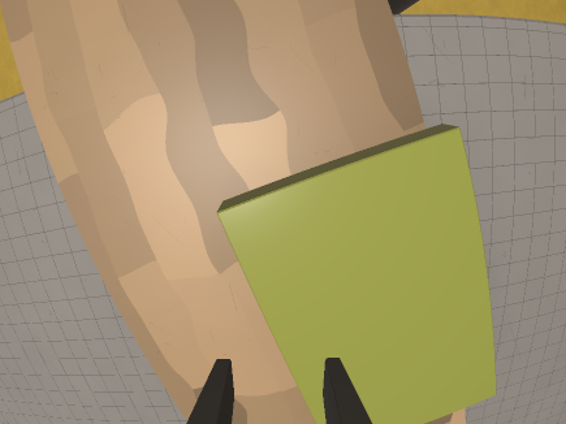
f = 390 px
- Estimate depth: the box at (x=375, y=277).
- 20.8 cm.
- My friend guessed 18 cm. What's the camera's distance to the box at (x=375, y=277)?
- 20.8 cm.
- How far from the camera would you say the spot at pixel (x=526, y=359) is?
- 26.2 cm.
